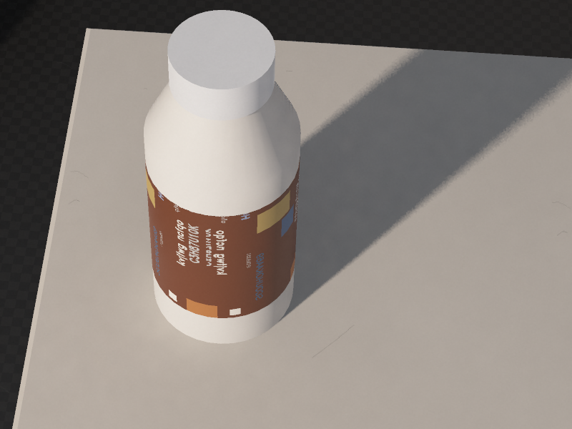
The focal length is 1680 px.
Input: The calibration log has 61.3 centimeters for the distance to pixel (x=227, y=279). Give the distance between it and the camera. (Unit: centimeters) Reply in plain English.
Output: The distance from the camera to pixel (x=227, y=279) is 61.3 centimeters.
